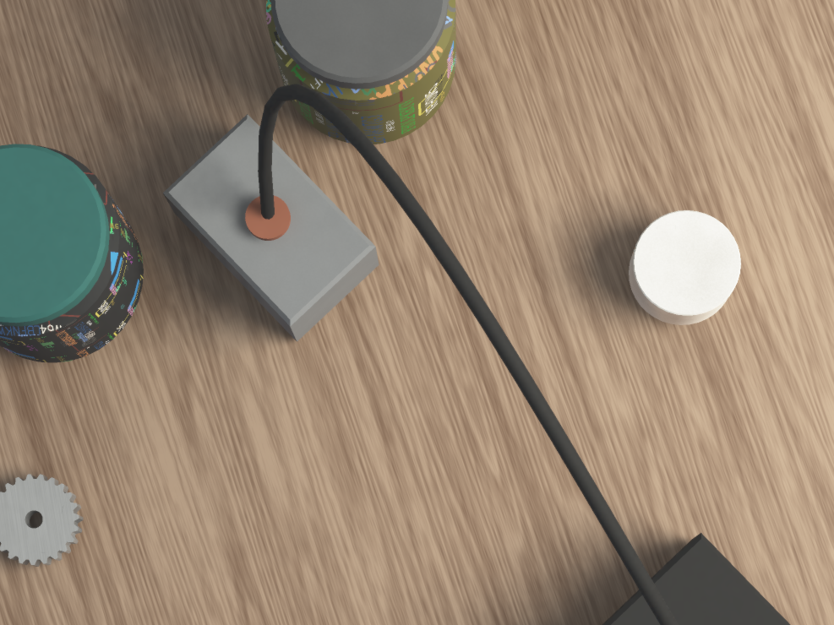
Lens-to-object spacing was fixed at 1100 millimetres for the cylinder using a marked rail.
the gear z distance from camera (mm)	1125
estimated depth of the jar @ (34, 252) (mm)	1044
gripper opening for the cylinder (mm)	44
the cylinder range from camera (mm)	1100
